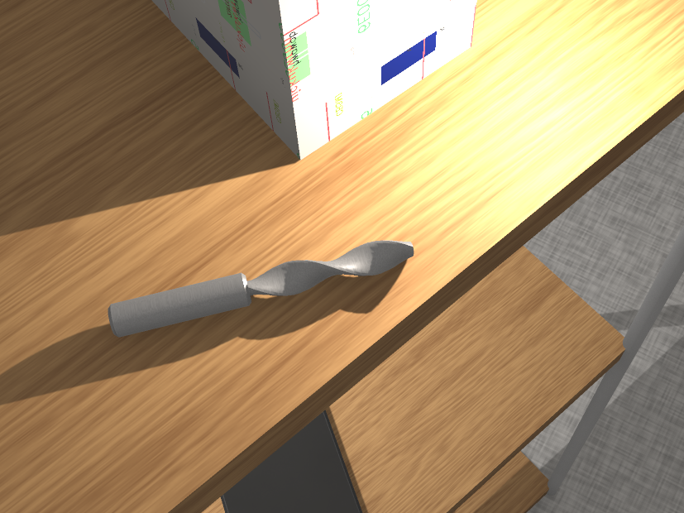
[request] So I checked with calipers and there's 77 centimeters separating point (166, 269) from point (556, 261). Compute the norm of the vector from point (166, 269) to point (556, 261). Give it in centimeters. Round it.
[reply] 77 centimeters
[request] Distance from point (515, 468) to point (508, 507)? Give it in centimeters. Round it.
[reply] 4 centimeters
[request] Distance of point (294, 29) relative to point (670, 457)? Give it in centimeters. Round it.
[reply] 76 centimeters
